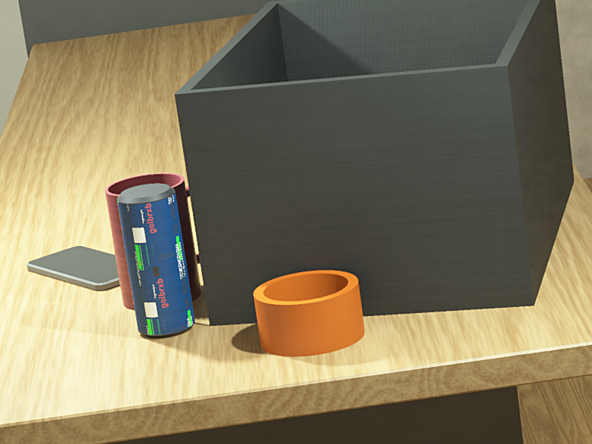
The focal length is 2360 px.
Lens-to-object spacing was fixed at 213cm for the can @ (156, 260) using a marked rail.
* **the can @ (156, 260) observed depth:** 213cm.
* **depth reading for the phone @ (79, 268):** 238cm.
